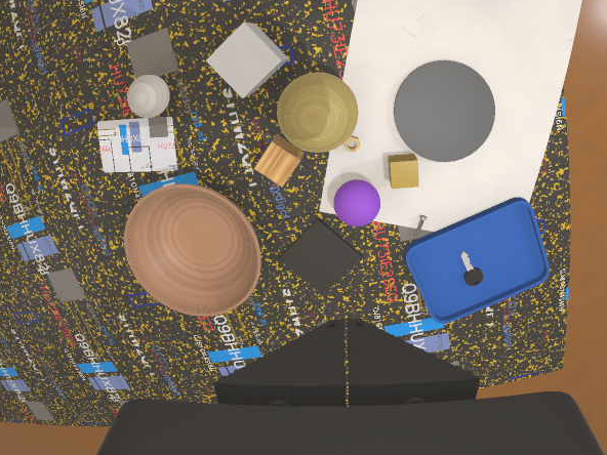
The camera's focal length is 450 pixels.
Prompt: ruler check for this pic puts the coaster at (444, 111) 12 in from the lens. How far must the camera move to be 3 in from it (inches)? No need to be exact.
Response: That comes to 9 in.

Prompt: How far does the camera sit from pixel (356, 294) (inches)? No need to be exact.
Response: The depth of pixel (356, 294) is 15 in.

